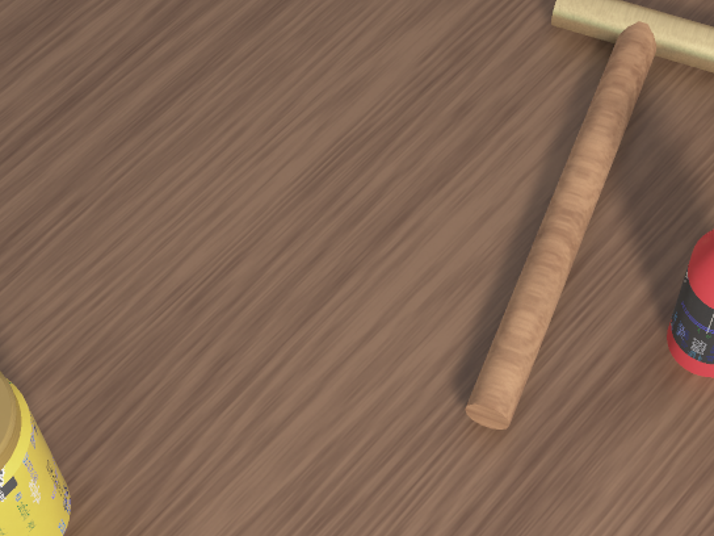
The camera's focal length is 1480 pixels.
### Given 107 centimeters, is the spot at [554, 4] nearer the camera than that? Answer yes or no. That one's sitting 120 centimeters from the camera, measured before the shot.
No.

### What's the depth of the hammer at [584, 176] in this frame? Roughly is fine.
107 centimeters.

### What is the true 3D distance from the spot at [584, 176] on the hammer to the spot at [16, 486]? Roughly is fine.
46 centimeters.

